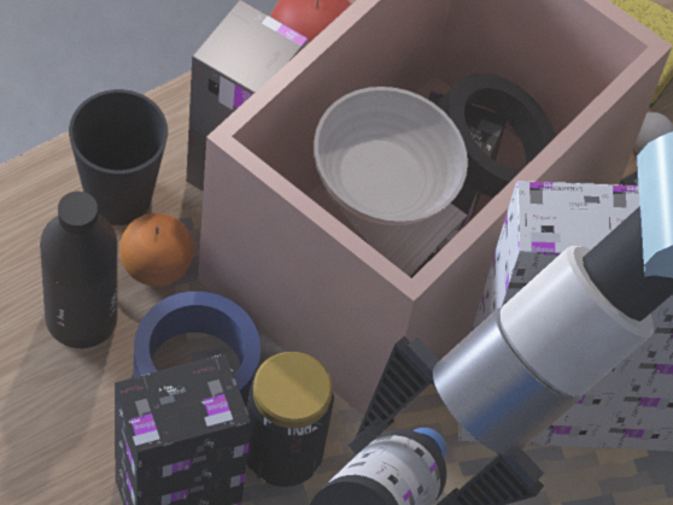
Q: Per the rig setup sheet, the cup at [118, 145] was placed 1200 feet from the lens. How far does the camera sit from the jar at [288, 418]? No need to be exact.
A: 6 feet
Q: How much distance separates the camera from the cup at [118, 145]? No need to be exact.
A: It looks closer to 6 feet, so I'd double-check that 1200 feet.
